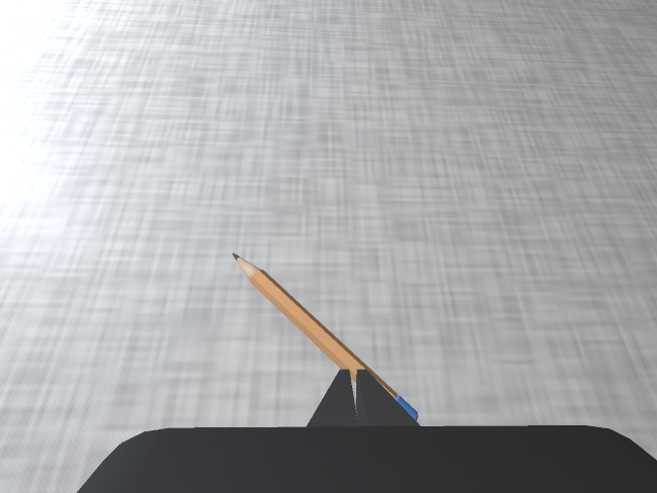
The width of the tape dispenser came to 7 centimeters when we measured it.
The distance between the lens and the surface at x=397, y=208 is 19.1 centimeters.
